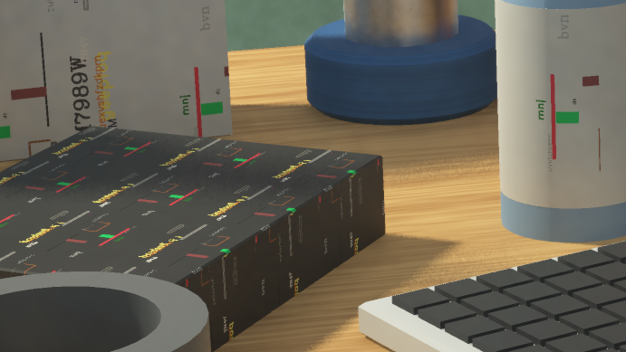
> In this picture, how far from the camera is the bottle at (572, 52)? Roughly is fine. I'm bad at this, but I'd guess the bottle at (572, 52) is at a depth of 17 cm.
roughly 111 cm
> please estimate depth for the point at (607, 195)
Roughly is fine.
roughly 113 cm
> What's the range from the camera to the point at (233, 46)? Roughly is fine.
roughly 457 cm
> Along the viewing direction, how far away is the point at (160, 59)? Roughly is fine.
roughly 129 cm
